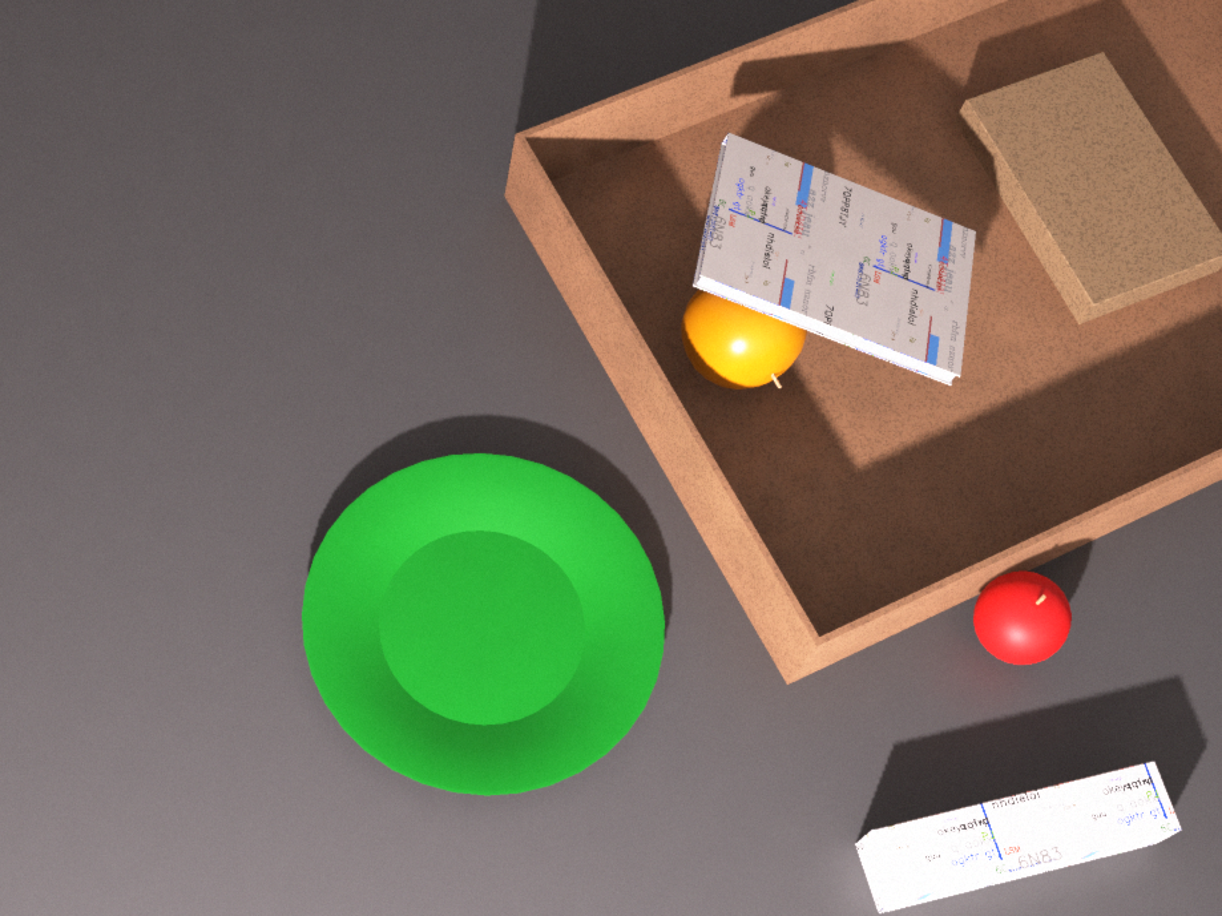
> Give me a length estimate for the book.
approx. 7.3 inches
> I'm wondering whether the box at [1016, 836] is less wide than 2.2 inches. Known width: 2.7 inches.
no
